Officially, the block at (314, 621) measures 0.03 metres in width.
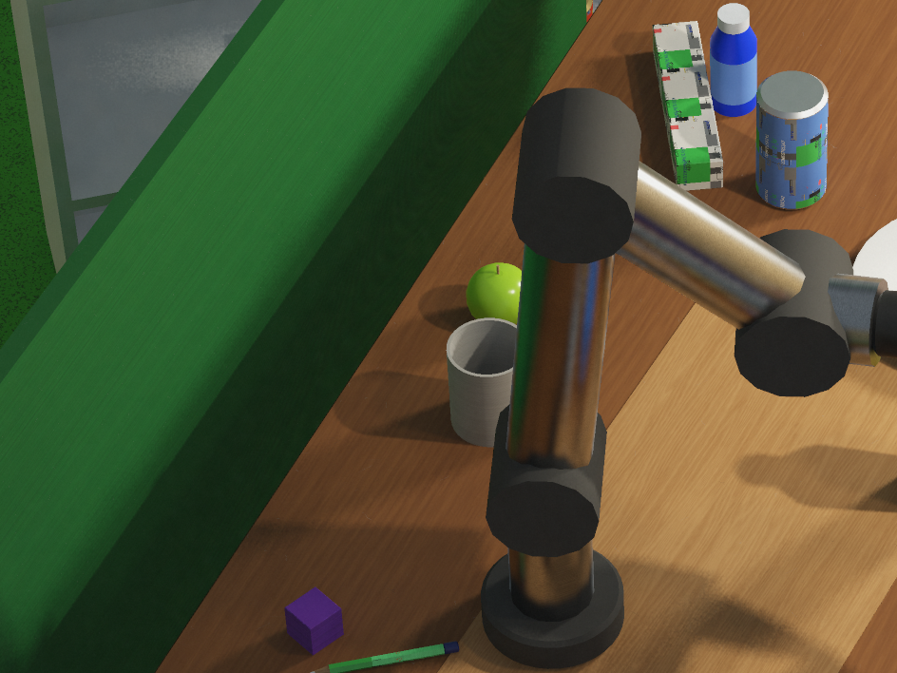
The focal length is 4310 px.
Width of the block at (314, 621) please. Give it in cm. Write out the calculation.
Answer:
Actual size = 3.0 cm (your figure)
Answer: 3.0 cm
